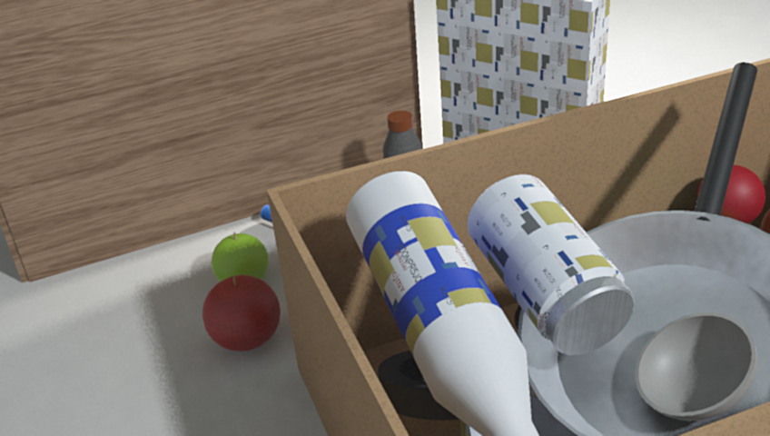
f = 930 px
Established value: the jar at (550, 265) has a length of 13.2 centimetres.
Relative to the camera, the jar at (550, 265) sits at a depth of 59.6 centimetres.
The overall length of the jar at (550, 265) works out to 13.2 centimetres.
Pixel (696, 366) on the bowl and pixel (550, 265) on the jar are 12.6 centimetres apart.
